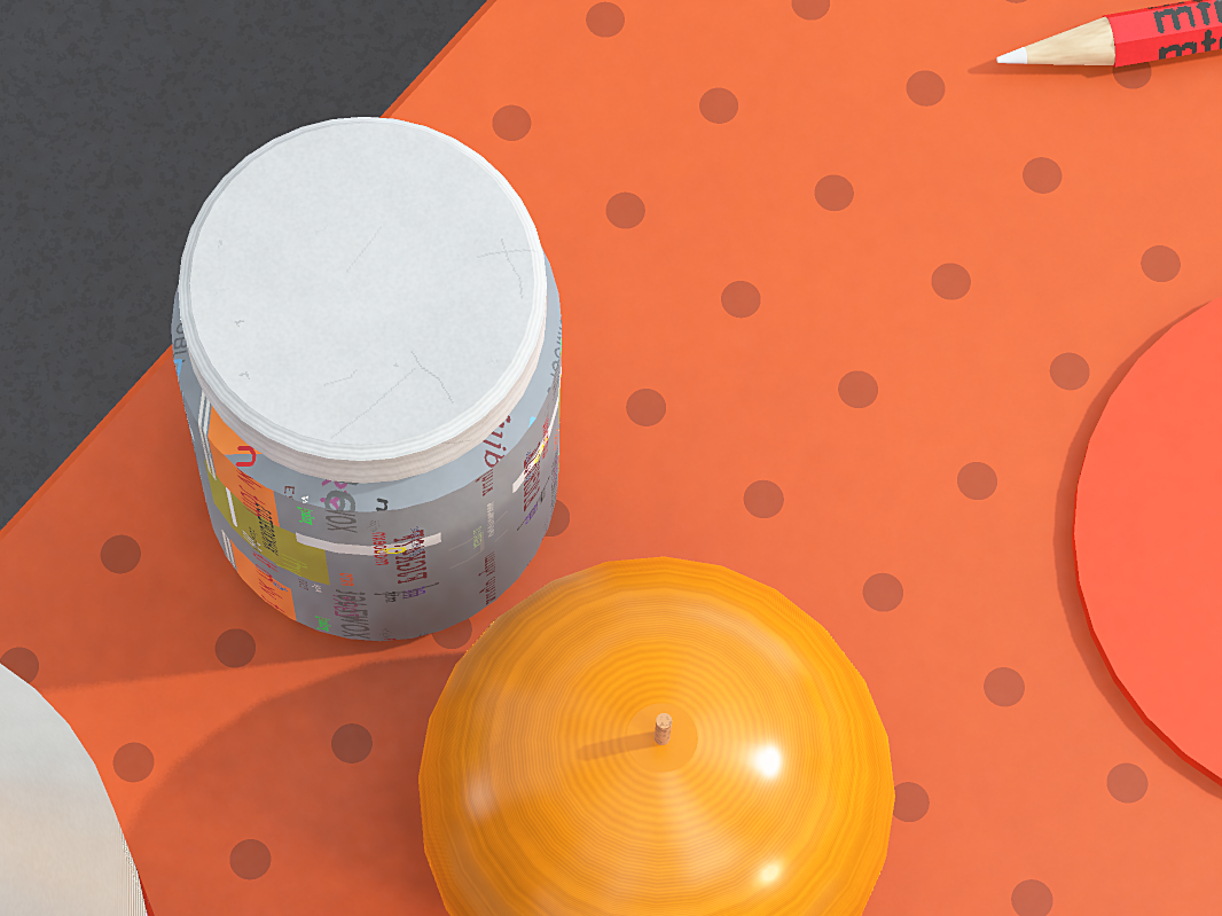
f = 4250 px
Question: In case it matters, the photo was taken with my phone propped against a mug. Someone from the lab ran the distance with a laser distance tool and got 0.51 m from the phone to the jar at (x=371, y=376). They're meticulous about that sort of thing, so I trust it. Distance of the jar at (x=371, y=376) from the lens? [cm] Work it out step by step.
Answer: Depth ≈ 51.0 cm (as stated)
Answer: 51.0 cm
